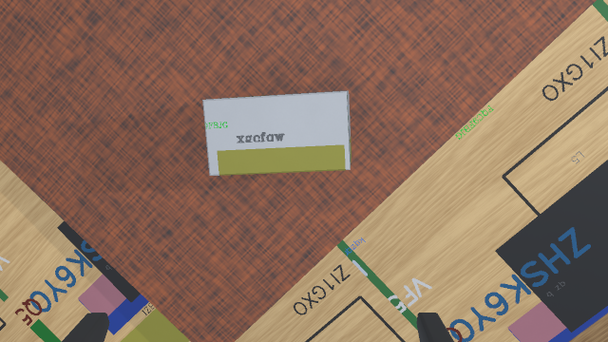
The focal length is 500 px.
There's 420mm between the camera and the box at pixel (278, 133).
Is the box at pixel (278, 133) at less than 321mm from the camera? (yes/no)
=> no
